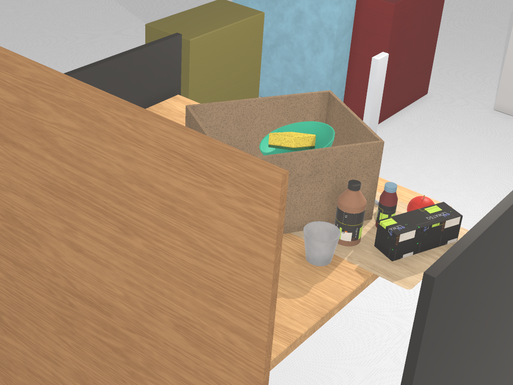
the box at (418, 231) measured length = 0.22 meters.
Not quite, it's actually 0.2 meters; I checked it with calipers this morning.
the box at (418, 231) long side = 0.2 meters.
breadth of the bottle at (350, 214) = 0.06 meters.
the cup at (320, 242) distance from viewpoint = 1.72 meters.
